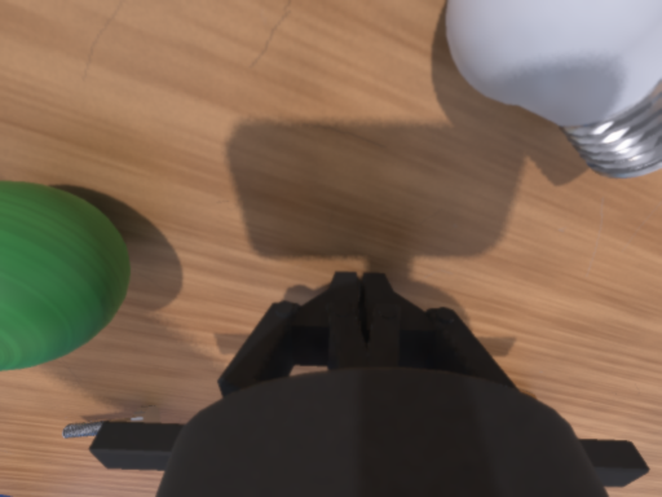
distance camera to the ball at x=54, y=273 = 6 centimetres.
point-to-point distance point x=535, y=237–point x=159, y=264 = 11 centimetres.
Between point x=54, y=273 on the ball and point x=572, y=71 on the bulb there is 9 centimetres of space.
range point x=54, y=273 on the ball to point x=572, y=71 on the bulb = 9 centimetres.
